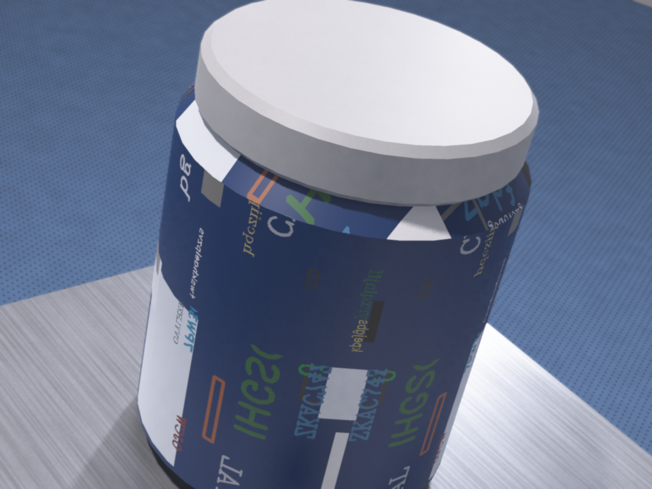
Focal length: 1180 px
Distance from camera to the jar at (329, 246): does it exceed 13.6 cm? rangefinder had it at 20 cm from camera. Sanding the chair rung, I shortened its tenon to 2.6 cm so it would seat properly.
yes
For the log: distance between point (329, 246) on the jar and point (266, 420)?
about 4.1 cm
